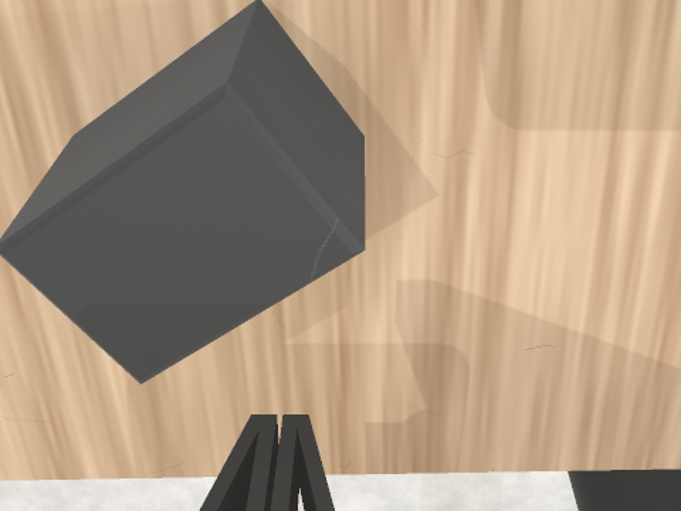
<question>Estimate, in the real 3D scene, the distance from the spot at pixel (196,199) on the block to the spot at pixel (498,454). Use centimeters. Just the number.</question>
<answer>11.5</answer>
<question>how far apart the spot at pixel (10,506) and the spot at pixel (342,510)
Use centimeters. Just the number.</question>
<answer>55.5</answer>
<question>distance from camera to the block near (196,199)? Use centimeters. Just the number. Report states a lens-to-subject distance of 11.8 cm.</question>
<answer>11.8</answer>
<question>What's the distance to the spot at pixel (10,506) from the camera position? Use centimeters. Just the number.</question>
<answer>144.3</answer>
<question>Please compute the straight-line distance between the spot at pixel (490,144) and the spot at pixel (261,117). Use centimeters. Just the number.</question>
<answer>5.9</answer>
